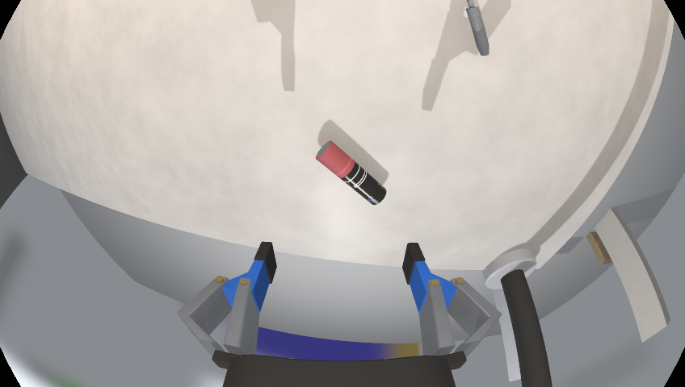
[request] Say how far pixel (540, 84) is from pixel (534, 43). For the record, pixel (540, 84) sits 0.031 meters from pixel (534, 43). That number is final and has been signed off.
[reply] 0.031 meters
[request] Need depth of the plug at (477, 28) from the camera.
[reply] 0.093 meters from the camera.
